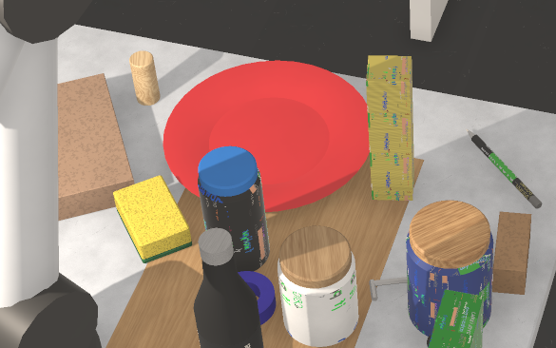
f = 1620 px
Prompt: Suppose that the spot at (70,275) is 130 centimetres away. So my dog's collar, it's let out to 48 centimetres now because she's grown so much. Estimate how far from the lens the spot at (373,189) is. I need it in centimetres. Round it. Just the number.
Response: 132

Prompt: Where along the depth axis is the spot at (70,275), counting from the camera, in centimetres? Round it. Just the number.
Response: 130

